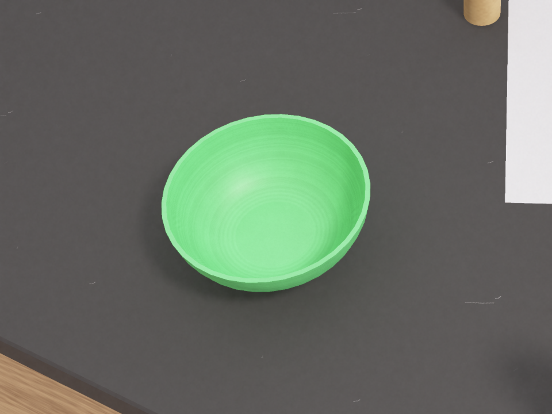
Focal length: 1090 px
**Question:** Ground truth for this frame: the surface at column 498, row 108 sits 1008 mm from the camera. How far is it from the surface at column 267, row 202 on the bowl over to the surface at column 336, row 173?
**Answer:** 69 mm

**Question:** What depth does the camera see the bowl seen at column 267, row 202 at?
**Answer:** 973 mm

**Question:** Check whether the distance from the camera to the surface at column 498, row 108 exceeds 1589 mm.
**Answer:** no

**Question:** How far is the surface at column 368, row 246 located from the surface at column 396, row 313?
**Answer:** 72 mm

